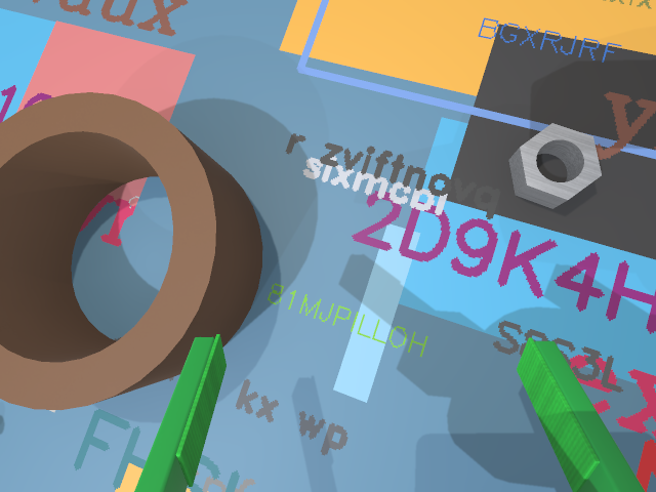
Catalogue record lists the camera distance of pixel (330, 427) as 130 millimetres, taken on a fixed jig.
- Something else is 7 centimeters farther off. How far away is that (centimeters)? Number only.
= 20
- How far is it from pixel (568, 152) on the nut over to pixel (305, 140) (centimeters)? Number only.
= 8.7
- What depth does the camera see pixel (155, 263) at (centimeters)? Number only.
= 14.7
